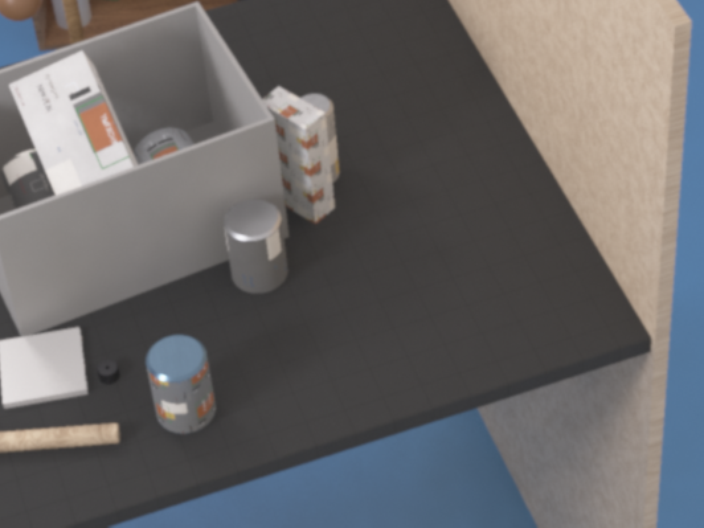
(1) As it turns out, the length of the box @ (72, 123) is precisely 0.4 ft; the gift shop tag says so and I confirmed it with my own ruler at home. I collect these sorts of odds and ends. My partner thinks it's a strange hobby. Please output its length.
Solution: 0.4 ft.
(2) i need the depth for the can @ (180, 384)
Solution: About 6.3 ft.
